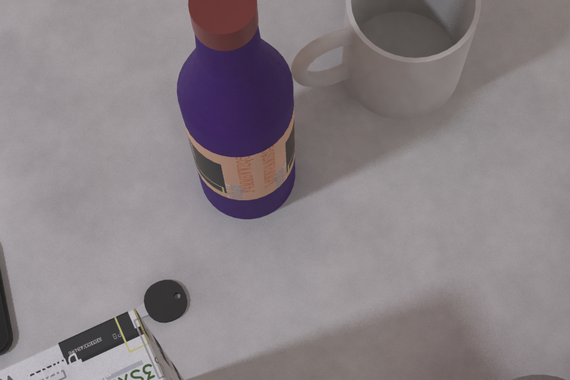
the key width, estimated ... 0.026 meters
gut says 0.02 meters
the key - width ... 0.026 meters
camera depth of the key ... 0.679 meters
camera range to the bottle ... 0.547 meters
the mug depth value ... 0.73 meters
